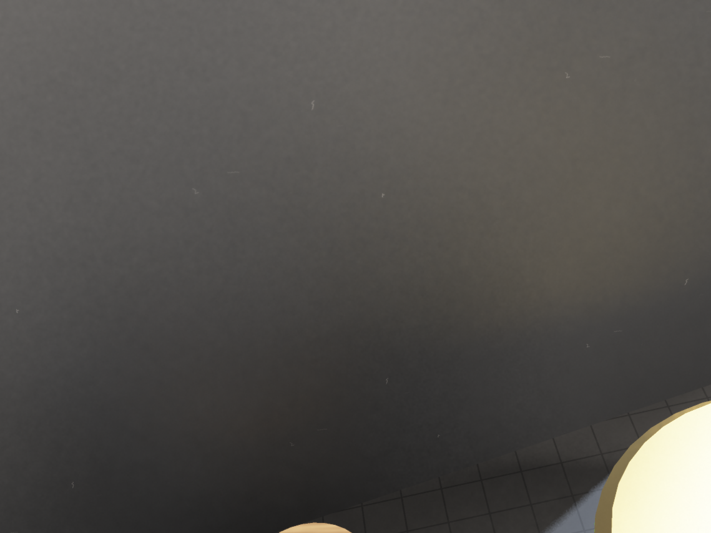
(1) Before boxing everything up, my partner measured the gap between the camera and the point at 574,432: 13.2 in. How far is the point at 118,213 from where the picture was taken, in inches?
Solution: 9.6
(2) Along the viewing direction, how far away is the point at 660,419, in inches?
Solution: 13.1
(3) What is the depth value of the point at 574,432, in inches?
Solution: 13.2
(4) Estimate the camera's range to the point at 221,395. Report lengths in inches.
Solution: 11.3
